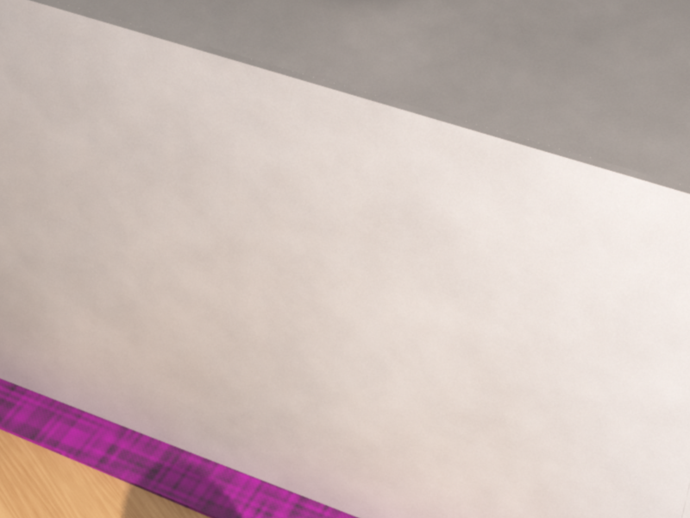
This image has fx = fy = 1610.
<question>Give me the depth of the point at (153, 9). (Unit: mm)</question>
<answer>684 millimeters.</answer>
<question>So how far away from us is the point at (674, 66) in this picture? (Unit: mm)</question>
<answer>655 millimeters.</answer>
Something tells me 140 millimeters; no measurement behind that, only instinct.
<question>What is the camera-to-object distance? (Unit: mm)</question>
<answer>655 millimeters.</answer>
